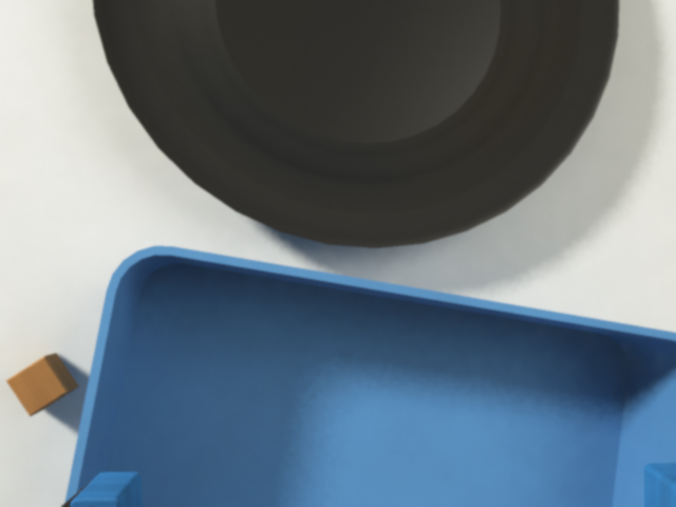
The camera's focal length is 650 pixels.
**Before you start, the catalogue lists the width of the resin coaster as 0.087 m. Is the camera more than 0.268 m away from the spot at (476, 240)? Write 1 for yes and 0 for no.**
1

